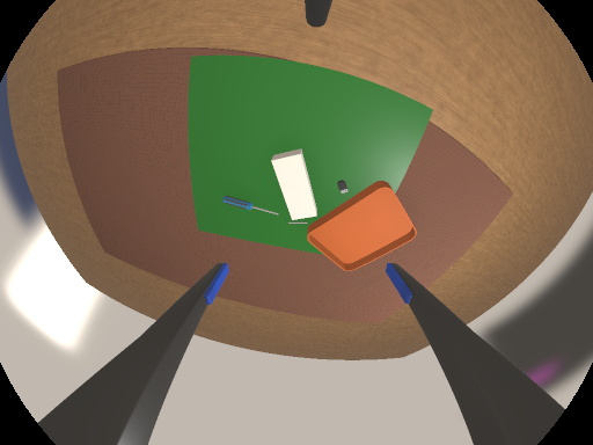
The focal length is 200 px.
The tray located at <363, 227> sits 476 mm from the camera.
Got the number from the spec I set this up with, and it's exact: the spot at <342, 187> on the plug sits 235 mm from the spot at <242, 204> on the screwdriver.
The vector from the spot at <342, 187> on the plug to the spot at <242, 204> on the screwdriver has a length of 235 mm.
